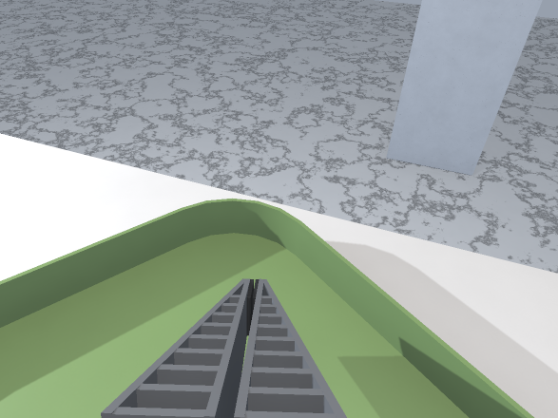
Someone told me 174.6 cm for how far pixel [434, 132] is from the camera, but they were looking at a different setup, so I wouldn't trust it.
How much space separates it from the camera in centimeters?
158.1 cm
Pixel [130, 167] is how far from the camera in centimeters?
30.2 cm
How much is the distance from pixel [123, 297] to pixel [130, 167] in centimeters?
12.8 cm
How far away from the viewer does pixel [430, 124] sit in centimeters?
156.9 cm
